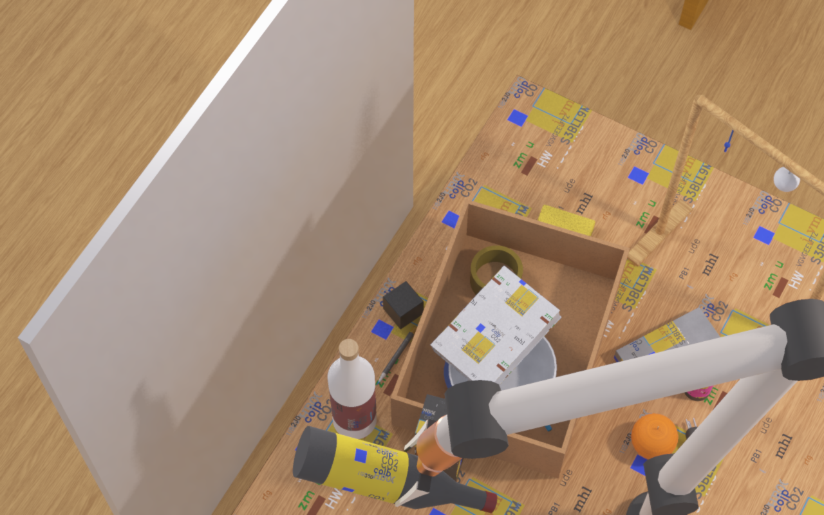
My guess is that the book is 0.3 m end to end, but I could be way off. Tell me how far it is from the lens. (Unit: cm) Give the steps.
True size ~ 19.0 cm
Edges: (458, 371), (533, 289)
Size in the image = sqrt((533 - 458)**2 + (371 - 289)**2) = 111 px
Focal length ~ 1550 px
Distance from the camera = focal length * true size / size in the image = 1550 * 19.0 / 111 = 265.3 cm
